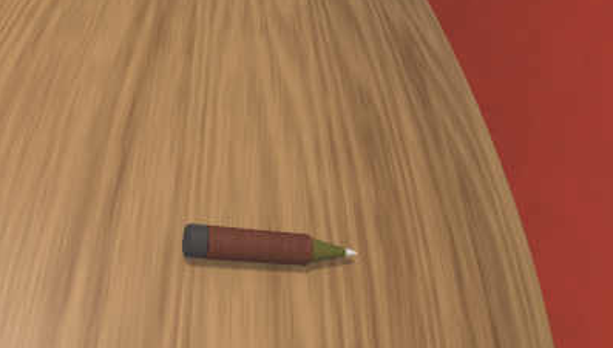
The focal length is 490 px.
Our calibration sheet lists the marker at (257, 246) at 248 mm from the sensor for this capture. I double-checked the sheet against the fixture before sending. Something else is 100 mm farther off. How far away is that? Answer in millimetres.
348
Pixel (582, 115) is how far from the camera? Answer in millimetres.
650
